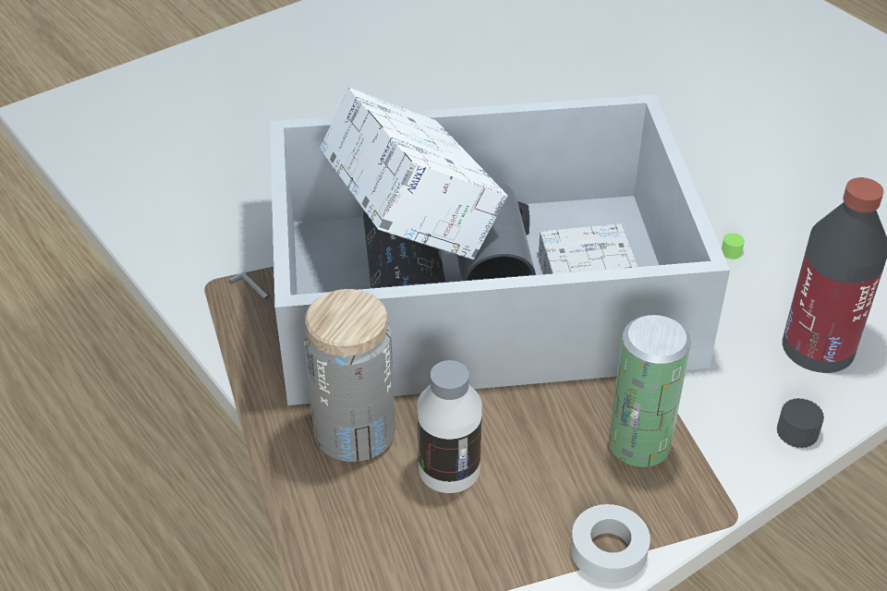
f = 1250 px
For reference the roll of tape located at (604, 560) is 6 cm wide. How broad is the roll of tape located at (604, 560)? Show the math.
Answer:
Real size ≈ 6.0 cm (given)
There's nothing to calculate: the width is 6.0 cm.
